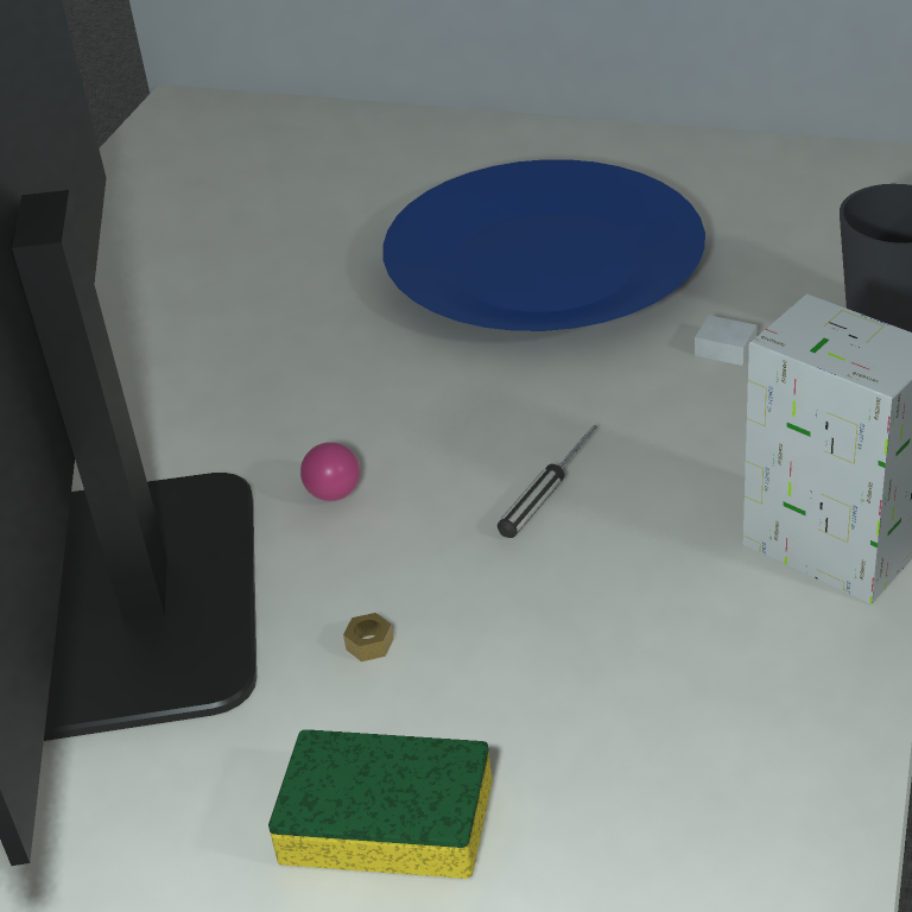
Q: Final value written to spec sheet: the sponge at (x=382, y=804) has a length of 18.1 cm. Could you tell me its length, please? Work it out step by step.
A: Real span ≈ 18.1 cm (as stated)
There's nothing to calculate: the length is 18.1 cm.
